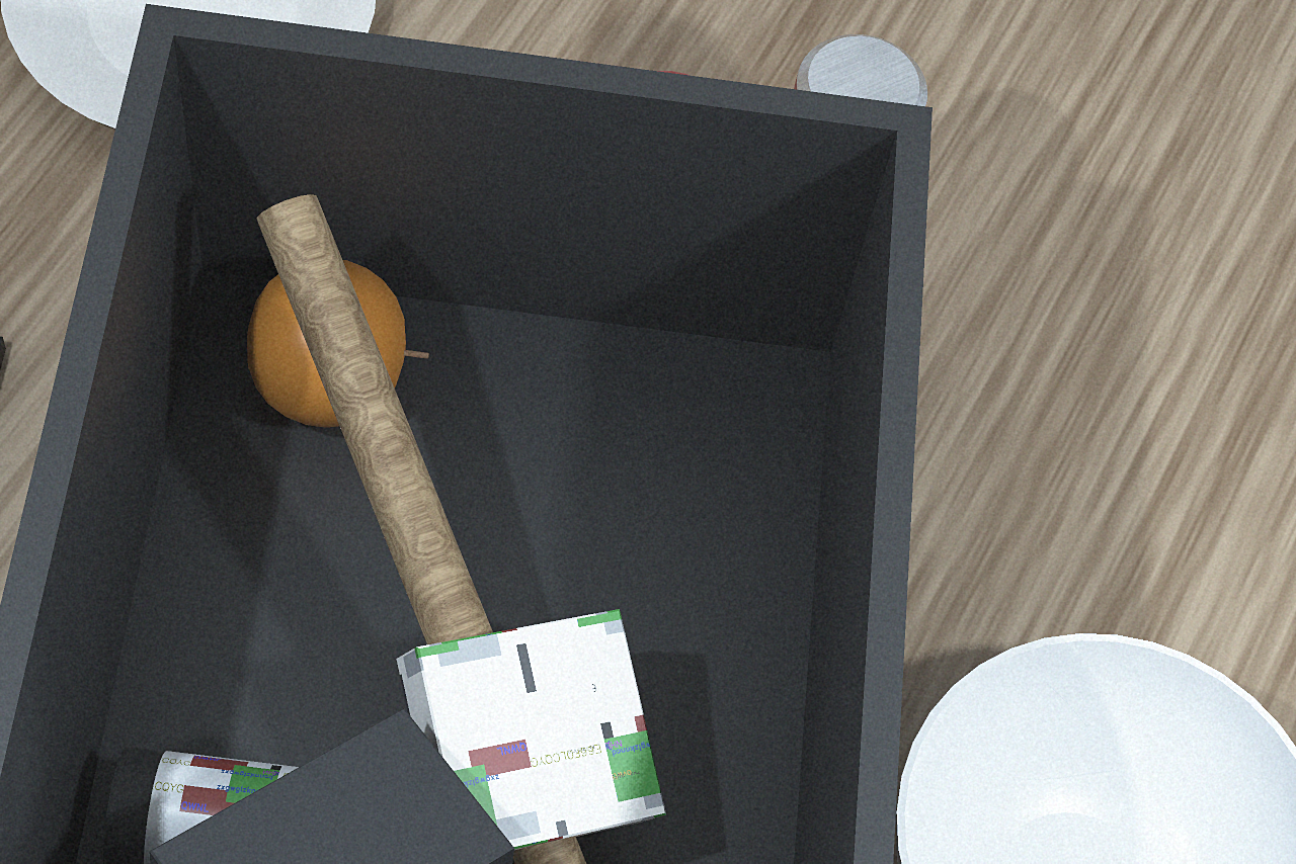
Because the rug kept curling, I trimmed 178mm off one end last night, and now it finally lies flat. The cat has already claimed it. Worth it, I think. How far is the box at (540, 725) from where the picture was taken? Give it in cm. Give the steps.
Real span ~ 7.9 cm
Edges: (441, 754), (641, 709)
Span in the image = sqrt((641 - 441)**2 + (754 - 709)**2) = 205 px
Focal length ~ 2530 px
Distance = focal length * real span / span in the image = 2530 * 7.9 / 205 = 97.5 cm
